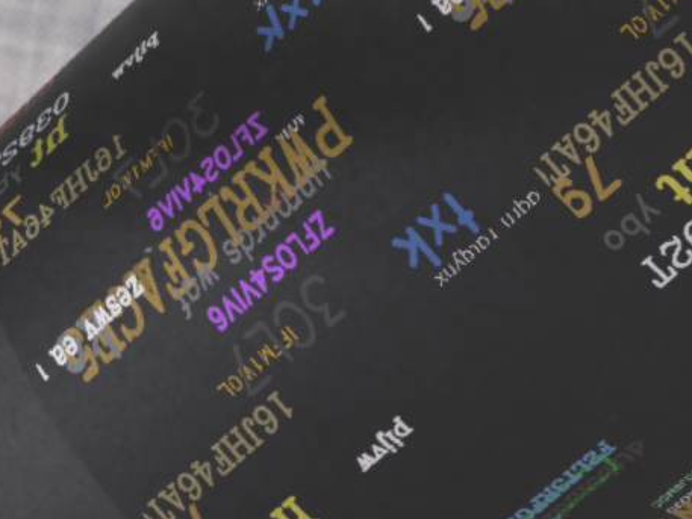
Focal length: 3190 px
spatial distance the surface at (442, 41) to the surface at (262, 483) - 4.9 cm.
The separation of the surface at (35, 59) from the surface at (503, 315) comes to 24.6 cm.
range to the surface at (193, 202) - 32.1 cm.
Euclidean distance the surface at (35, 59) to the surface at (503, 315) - 24.6 cm.
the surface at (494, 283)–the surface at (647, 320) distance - 1.5 cm.
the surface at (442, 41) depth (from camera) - 30.7 cm.
